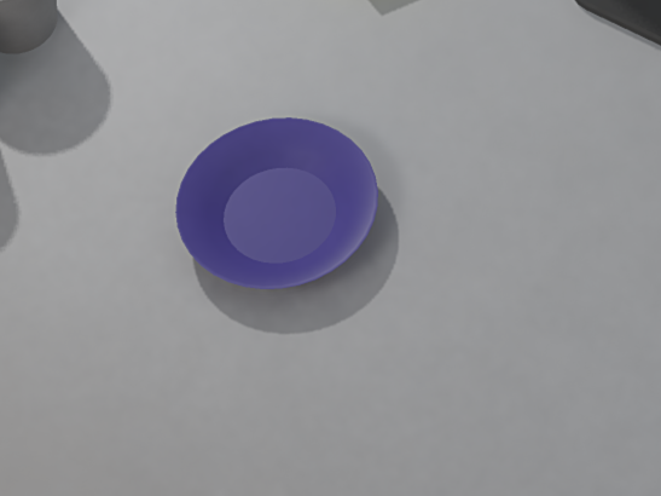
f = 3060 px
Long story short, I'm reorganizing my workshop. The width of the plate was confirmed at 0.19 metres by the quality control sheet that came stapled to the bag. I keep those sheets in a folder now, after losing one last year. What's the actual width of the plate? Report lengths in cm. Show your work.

Actual size ~ 19.0 cm (from the question)
So the width is 19.0 cm.
